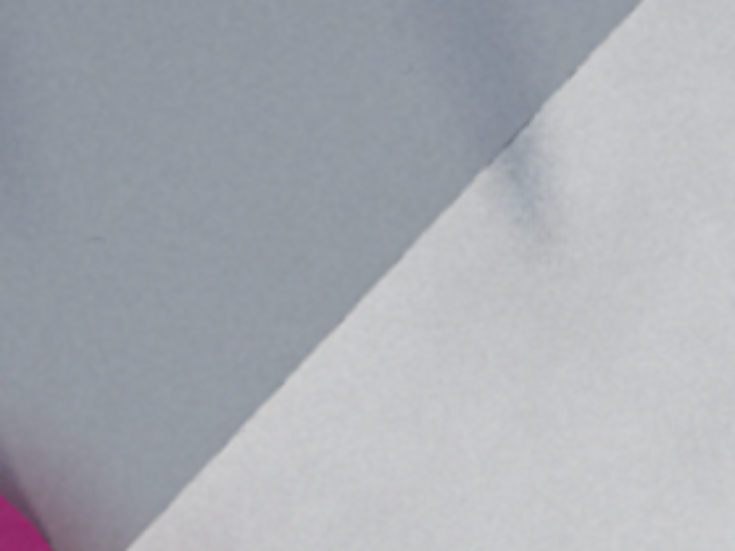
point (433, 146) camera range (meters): 0.218
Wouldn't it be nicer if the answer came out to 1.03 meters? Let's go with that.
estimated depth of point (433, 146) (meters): 0.218
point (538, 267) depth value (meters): 0.216
